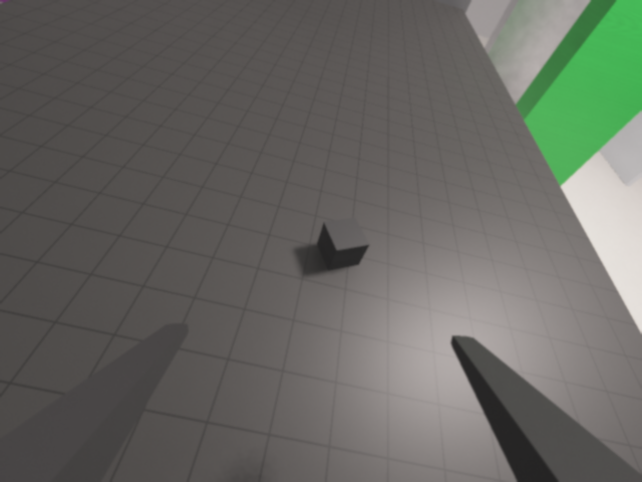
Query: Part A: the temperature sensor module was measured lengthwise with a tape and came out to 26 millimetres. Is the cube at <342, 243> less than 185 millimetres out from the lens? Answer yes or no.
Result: No.
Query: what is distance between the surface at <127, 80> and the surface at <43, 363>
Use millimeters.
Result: 302
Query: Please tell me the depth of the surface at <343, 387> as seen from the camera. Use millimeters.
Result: 189
